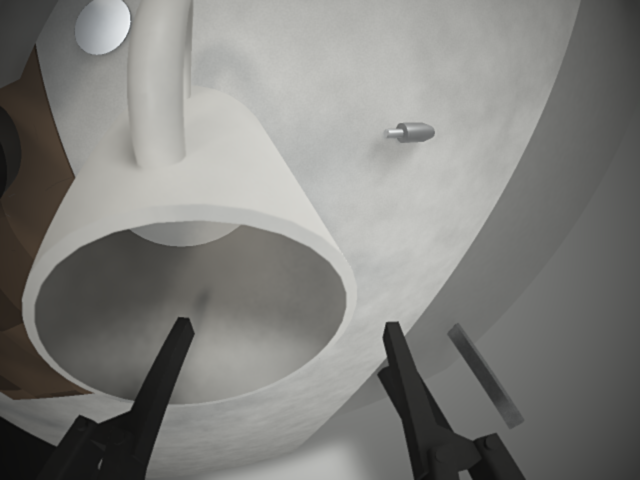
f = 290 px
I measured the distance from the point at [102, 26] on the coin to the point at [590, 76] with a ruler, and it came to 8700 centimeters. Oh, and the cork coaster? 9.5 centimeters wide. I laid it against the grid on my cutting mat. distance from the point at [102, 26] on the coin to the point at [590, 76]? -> I think there's been a mix-up: it looks like 234.9 centimeters, not 8700 centimeters.
